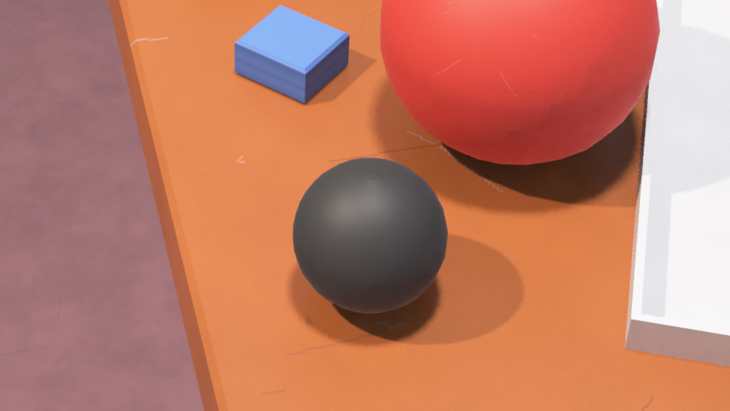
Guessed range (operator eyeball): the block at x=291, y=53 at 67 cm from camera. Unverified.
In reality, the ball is 3.9 cm wide.
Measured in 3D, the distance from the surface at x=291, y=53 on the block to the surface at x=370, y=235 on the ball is 10.2 cm.
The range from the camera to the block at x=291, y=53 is 50.1 cm.
